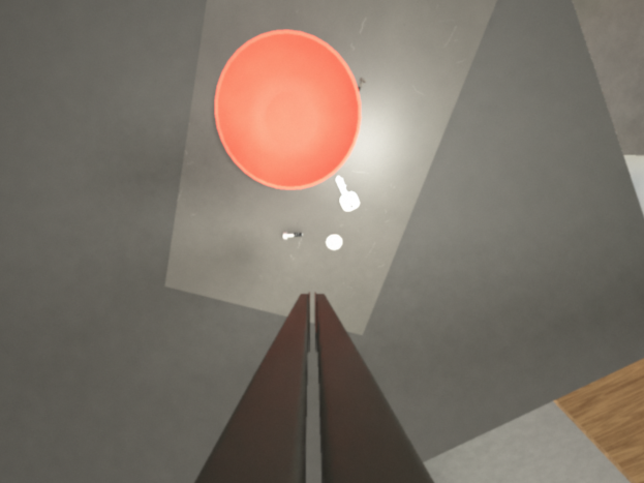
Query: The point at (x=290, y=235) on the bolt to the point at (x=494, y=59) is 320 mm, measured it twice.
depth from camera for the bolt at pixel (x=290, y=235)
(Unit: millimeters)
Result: 380 mm
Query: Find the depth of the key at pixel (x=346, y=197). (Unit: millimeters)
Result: 371 mm
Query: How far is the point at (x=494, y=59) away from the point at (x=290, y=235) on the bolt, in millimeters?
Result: 320 mm
